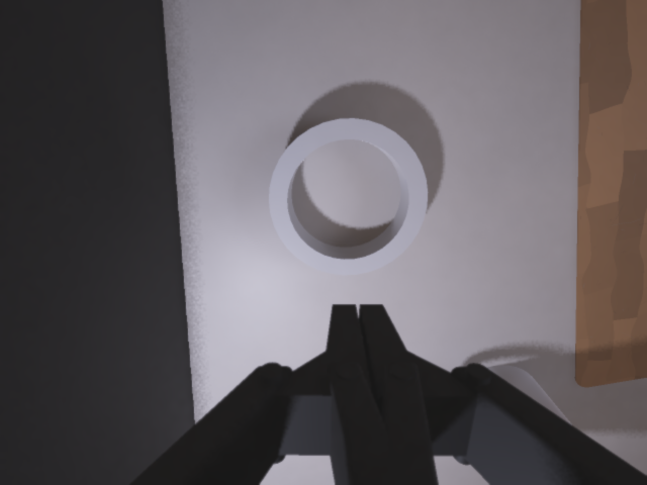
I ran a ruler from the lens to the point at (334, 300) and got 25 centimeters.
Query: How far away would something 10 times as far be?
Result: Going by the figure you gave, it's 250 centimeters.
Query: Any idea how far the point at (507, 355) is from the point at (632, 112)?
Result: It comes to 19.1 centimeters.
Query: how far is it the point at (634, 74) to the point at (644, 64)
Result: I get 0.7 centimeters.
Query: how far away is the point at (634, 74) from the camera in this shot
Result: That's 19.4 centimeters.
